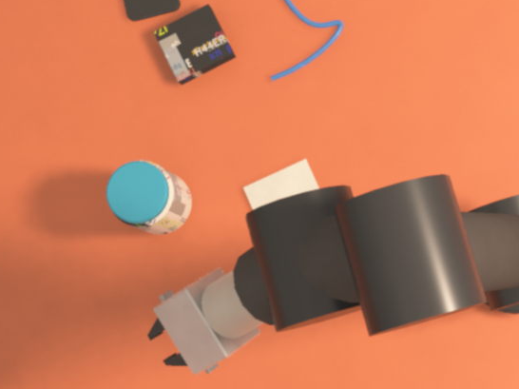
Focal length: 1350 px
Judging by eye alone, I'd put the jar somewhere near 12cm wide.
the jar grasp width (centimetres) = 7
